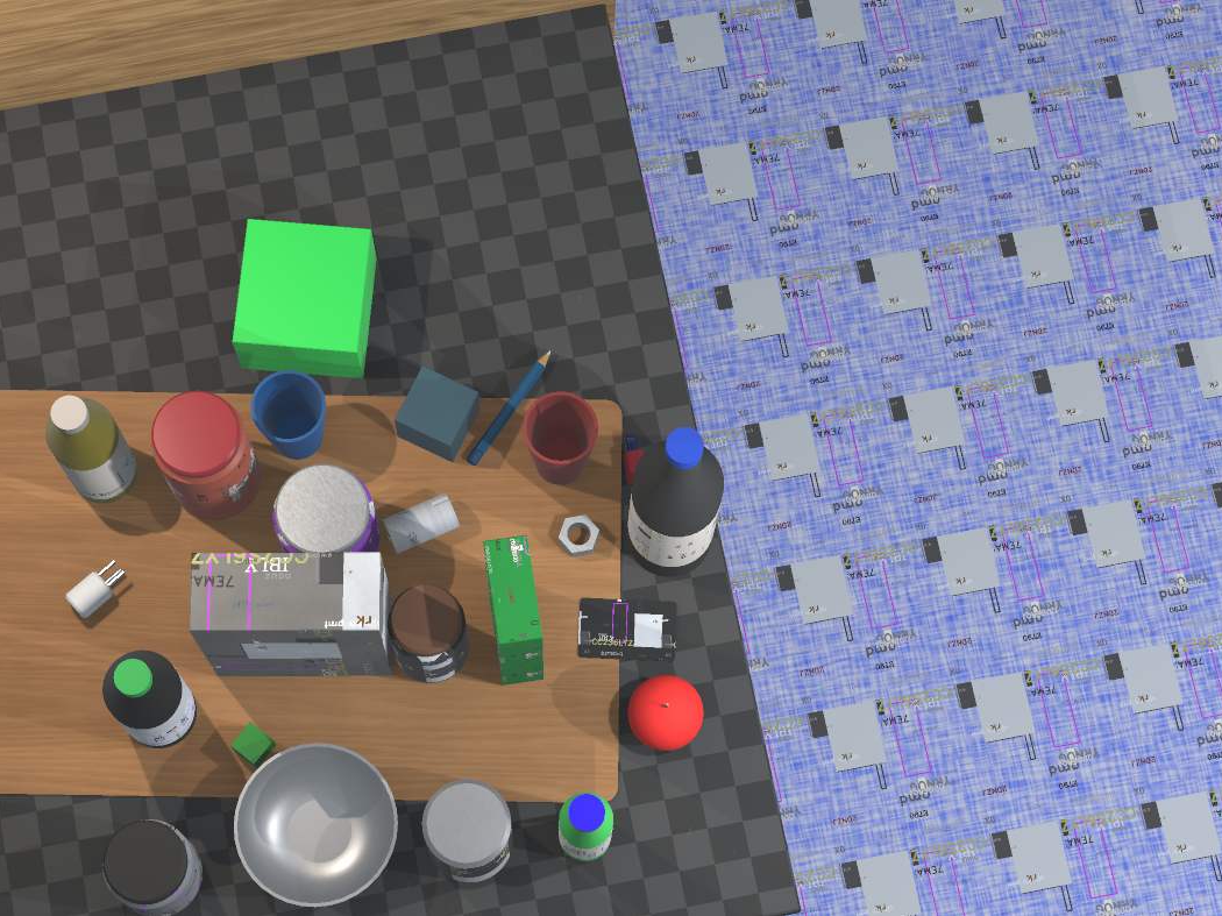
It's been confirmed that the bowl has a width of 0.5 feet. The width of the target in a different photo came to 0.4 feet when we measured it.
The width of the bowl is 0.5 feet.
